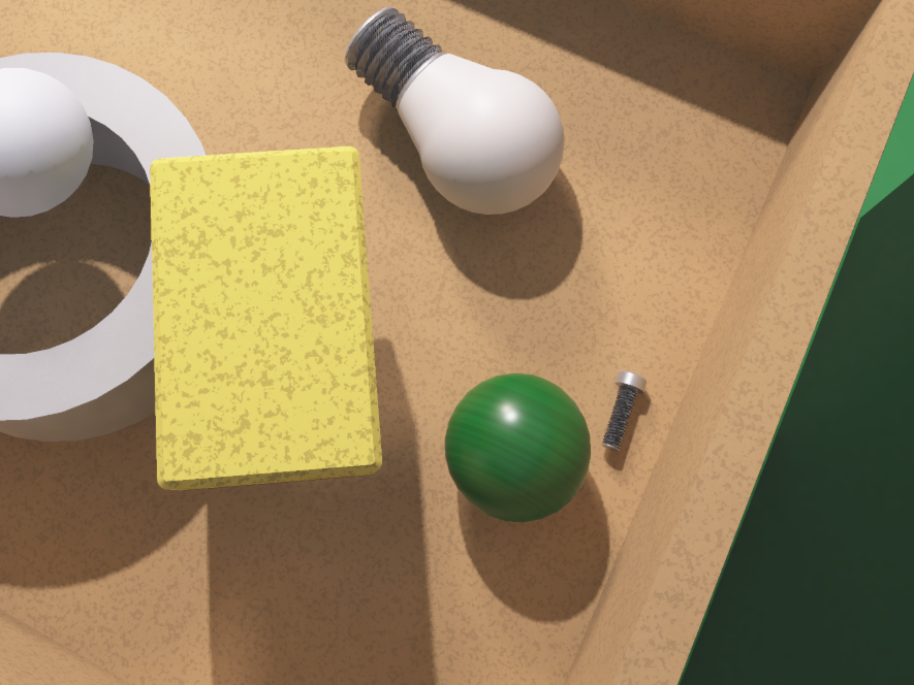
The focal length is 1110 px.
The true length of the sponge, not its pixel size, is 8.5 centimetres.
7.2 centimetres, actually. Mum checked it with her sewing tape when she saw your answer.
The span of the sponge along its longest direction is 7.2 centimetres.
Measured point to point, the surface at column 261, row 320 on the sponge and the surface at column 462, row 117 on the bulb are 8 centimetres apart.
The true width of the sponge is 4.6 centimetres.
